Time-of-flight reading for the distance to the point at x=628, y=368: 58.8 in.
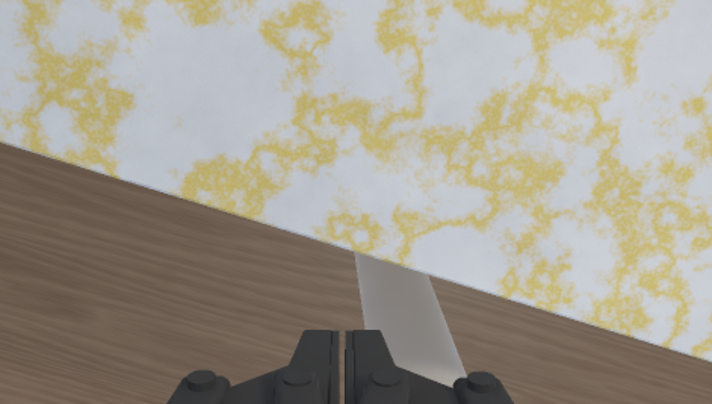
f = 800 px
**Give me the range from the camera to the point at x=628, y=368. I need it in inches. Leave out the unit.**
58.8

